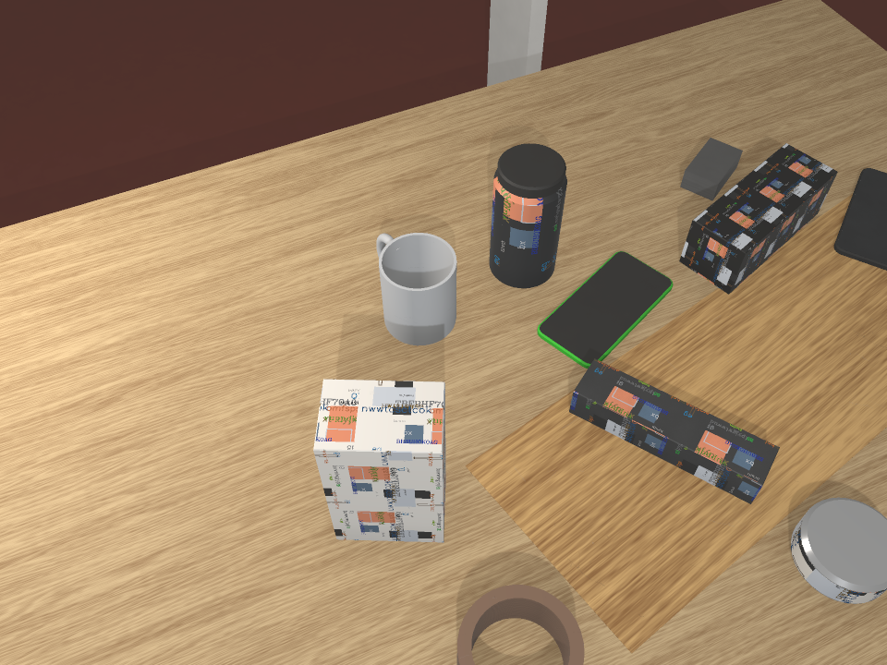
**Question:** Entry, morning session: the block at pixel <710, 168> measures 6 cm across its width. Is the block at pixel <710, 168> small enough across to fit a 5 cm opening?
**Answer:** no

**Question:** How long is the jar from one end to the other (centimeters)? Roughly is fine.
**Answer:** 20

